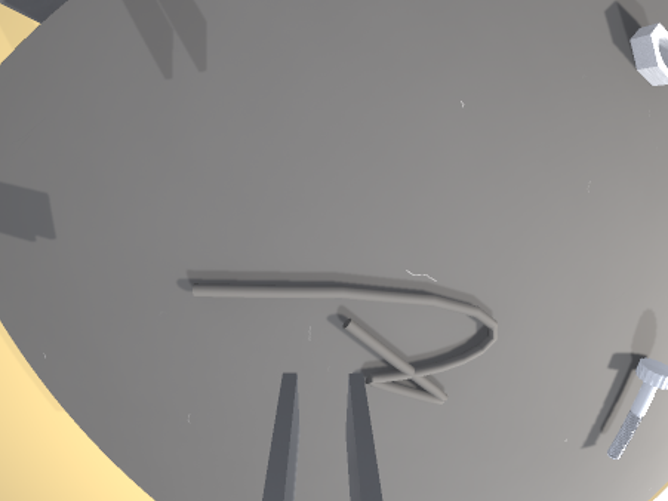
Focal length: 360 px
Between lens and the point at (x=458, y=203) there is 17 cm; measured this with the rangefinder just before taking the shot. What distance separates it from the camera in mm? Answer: 170
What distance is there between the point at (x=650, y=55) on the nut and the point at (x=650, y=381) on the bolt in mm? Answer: 239
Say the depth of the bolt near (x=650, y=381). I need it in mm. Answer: 196
